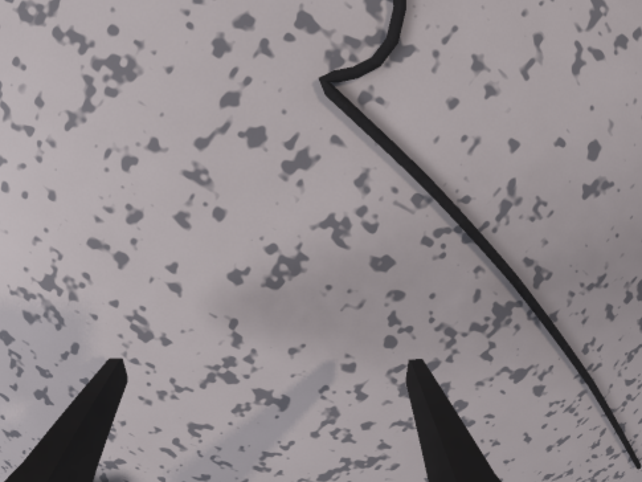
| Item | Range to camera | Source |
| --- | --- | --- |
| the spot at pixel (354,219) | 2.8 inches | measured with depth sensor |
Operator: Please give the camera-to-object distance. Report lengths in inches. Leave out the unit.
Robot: 2.8
